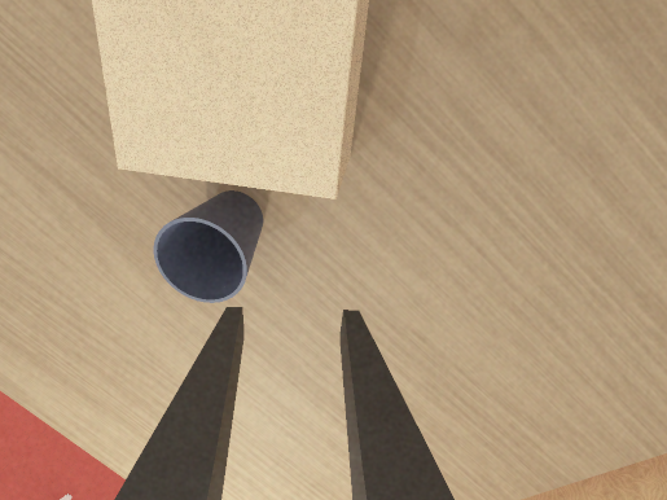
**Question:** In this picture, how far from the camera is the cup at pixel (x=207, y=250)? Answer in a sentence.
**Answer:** The cup at pixel (x=207, y=250) sits about 36.2 cm away.

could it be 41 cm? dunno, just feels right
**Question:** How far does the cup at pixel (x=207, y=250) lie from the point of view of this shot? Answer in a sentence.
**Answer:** It's roughly 36.2 cm from the lens.

